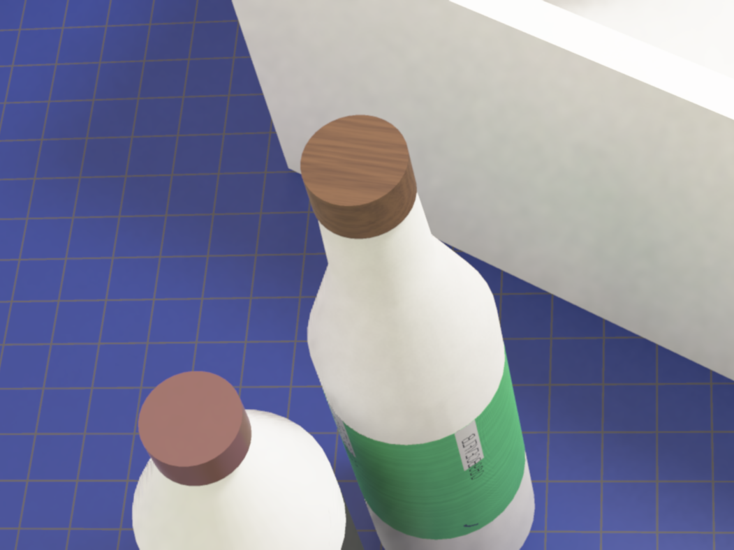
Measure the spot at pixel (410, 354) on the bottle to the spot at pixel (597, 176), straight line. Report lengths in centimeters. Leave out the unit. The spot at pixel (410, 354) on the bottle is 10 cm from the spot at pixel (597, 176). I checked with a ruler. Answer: 10
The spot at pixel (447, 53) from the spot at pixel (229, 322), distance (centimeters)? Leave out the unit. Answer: 13.9
